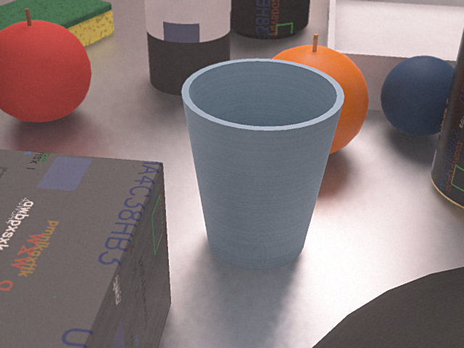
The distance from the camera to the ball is 36.3 centimetres.
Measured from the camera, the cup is 24.5 centimetres away.
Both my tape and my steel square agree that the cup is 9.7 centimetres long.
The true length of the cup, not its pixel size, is 9.7 centimetres.
